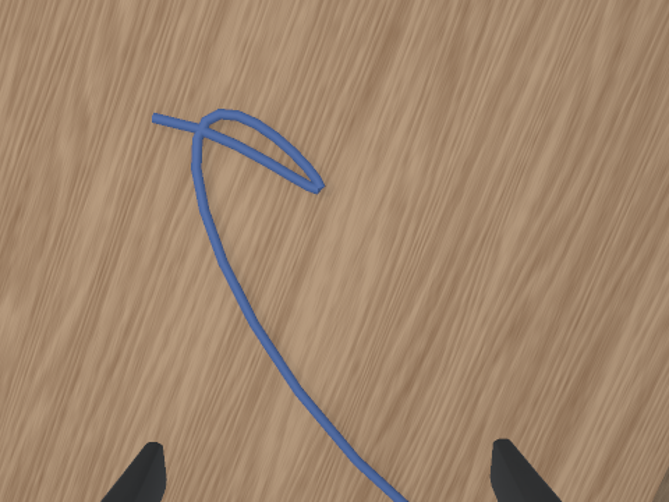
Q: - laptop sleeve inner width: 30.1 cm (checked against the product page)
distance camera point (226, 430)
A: 30.9 cm
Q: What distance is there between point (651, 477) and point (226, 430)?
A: 24.2 cm
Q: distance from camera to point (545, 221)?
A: 30.1 cm
